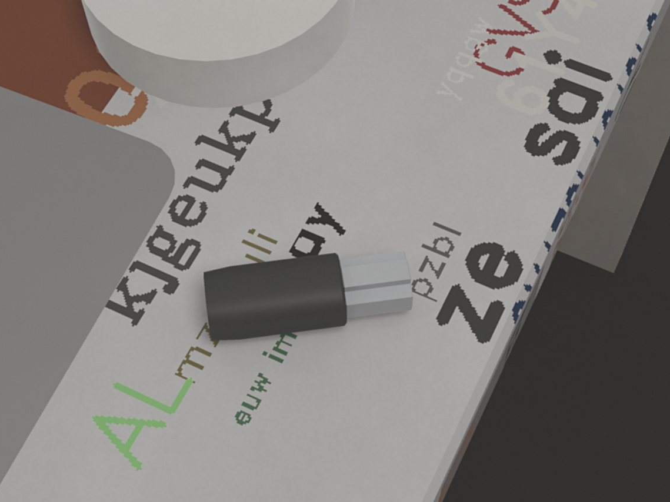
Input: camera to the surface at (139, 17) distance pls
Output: 29 cm
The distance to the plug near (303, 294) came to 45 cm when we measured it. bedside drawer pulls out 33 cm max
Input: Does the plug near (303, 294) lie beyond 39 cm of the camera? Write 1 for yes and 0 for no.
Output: 1
